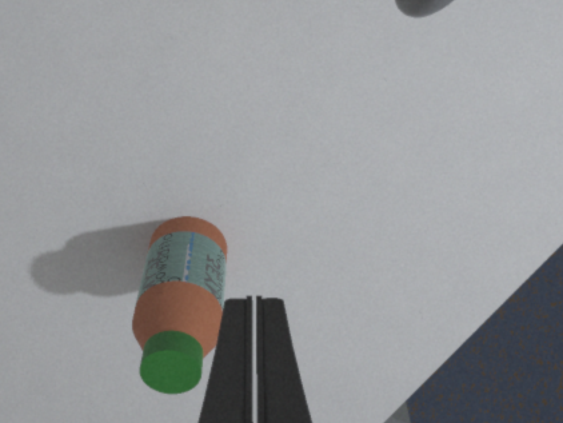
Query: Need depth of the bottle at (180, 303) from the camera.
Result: approx. 34.2 cm
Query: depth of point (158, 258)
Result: approx. 37.3 cm
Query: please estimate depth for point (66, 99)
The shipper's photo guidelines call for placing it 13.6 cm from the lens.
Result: approx. 35.6 cm
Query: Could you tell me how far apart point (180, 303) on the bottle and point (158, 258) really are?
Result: approx. 4.1 cm
